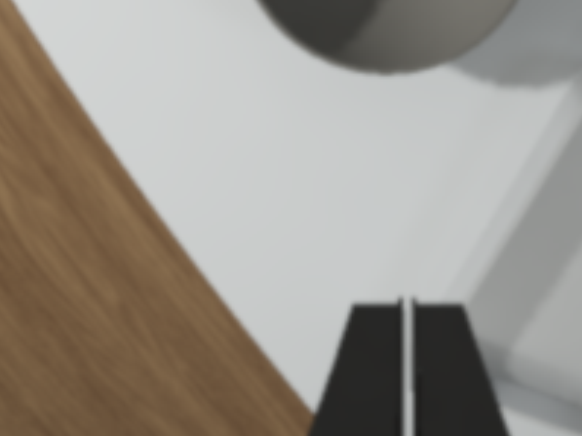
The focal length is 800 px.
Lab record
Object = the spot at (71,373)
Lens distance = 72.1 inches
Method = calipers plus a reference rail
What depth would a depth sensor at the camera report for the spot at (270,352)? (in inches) 21.7
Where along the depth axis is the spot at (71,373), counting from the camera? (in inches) 72.1
